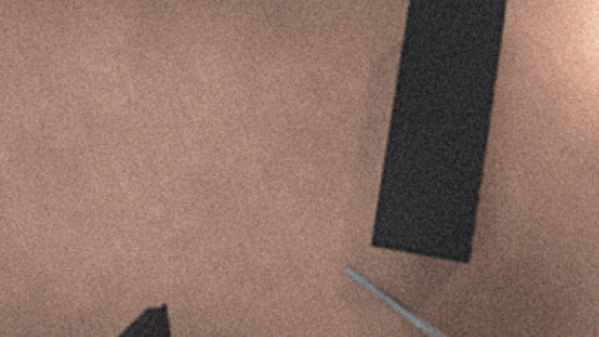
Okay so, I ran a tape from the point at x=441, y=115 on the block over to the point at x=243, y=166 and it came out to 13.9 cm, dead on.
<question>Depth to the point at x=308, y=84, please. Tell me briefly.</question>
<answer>The camera is 32.1 cm from the point at x=308, y=84.</answer>
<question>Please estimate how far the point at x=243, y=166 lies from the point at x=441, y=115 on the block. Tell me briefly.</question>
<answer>13.9 cm, going by the figure you gave.</answer>
